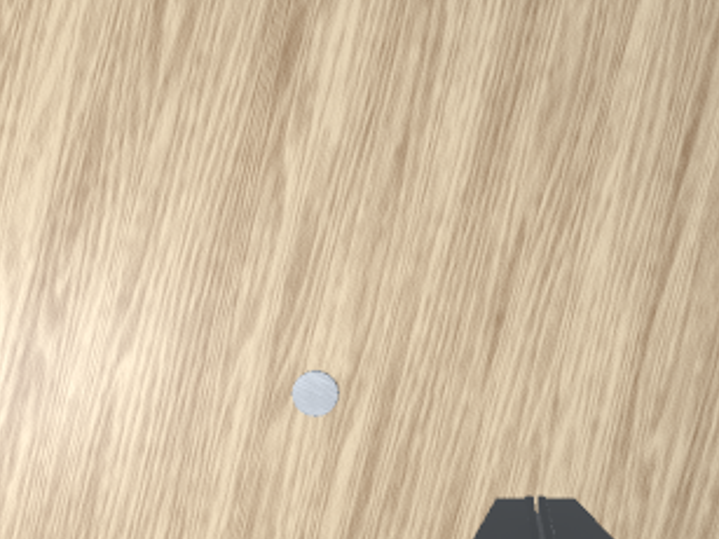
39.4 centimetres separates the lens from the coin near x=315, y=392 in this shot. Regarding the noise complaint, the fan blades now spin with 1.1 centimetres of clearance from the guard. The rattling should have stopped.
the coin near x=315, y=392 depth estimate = 39.4 centimetres.
